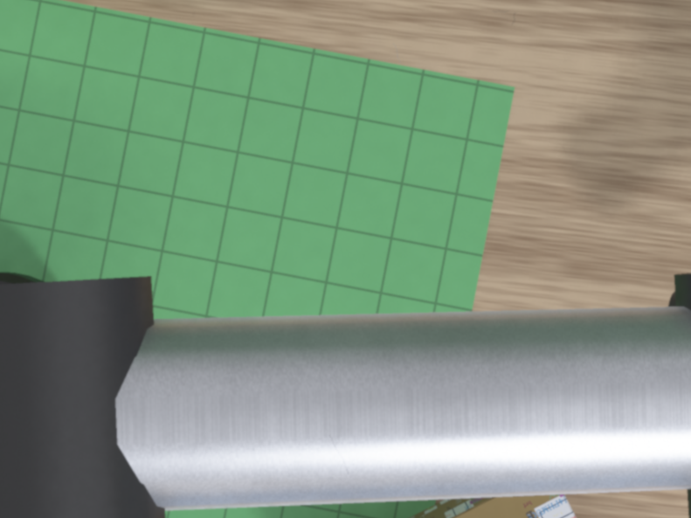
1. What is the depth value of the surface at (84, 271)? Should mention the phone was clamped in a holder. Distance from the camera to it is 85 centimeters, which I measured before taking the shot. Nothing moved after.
85 centimeters.
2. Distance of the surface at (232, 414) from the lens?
45.3 centimeters.
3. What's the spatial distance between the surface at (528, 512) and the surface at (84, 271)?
23.4 centimeters.
